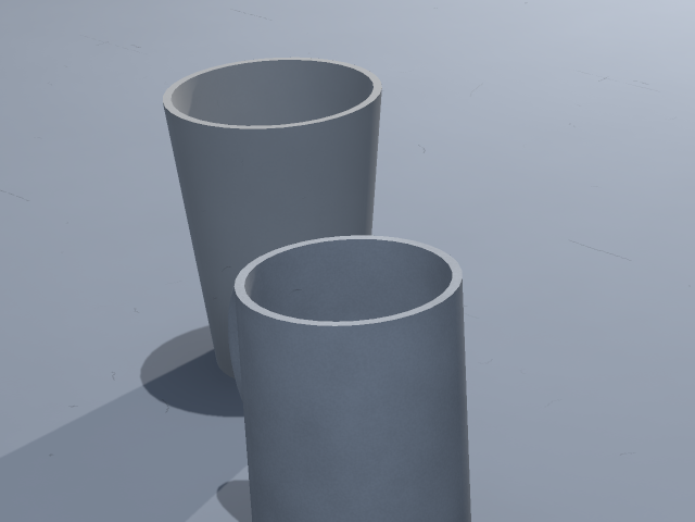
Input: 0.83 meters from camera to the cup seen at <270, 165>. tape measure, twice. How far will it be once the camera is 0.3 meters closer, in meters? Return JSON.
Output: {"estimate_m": 0.53}
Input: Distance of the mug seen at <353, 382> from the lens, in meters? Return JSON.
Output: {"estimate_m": 0.699}
